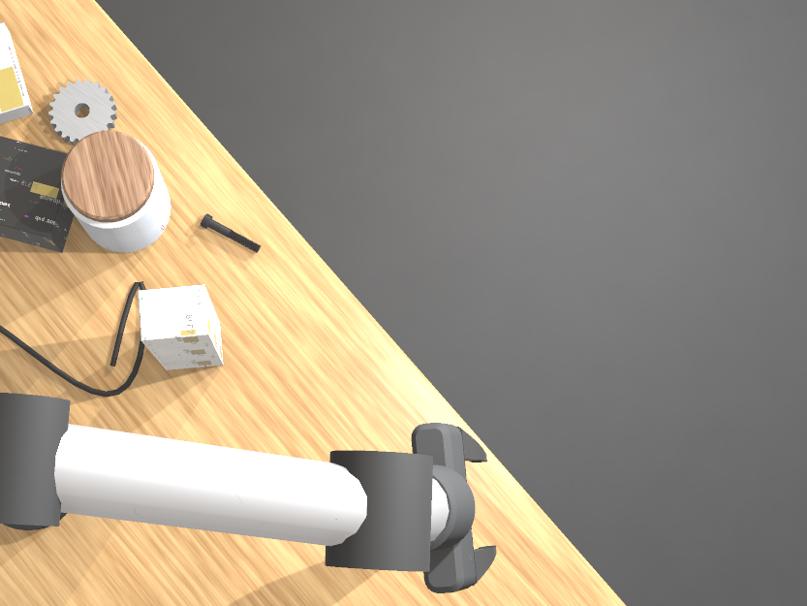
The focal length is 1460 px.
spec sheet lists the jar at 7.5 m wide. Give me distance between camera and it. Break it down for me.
7.5 m can't be right, so I'll go by the picture.
Real span: about 7.5 cm
Edge pixels: (75, 214), (157, 167)
Apparent span = sqrt((157 - 75)^2 + (214 - 167)^2) = 95 px
Depth = focal length * real span / apparent span = 1460 * 7.5 / 95 = 115.3 cm
